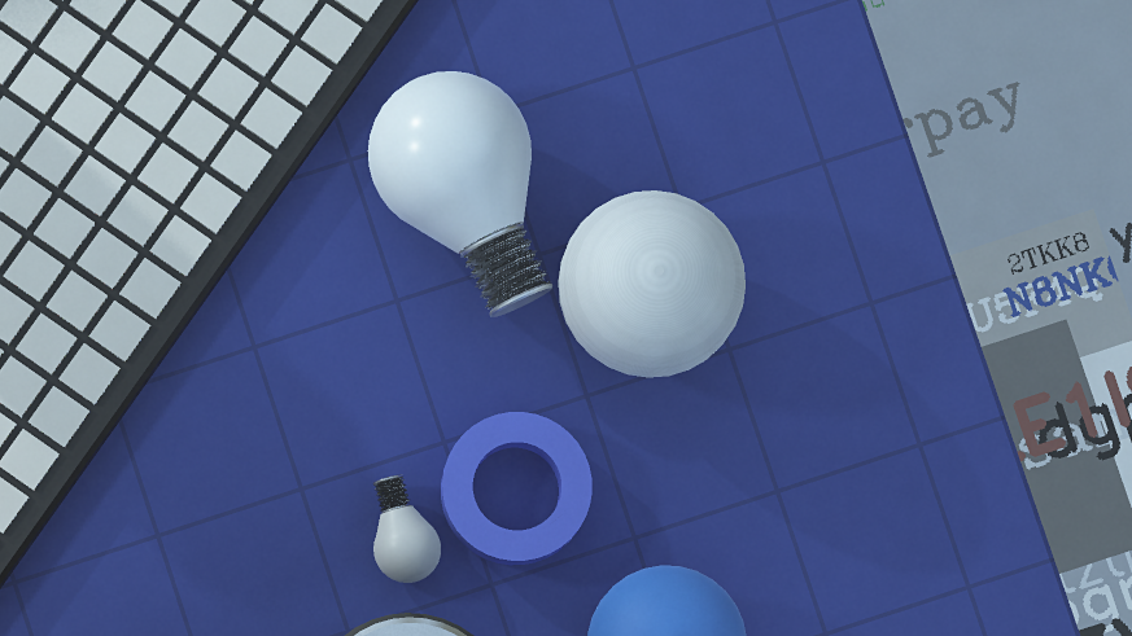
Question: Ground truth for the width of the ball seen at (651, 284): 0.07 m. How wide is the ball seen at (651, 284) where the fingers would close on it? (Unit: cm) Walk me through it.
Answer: True size = 7.0 cm (as stated)
So the width is 7.0 cm.
